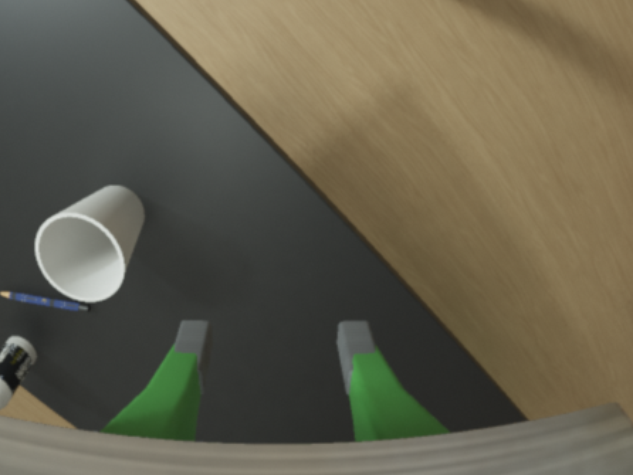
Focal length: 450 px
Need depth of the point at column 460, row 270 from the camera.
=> The camera is 146.4 centimeters from the point at column 460, row 270.
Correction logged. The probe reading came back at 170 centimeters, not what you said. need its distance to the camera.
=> You said it's 170 centimeters.
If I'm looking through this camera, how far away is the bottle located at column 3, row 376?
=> Depth: 52.1 centimeters.
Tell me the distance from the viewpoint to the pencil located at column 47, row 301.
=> The depth is 55.8 centimeters.
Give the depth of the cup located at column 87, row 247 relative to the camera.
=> That's 48.4 centimeters.
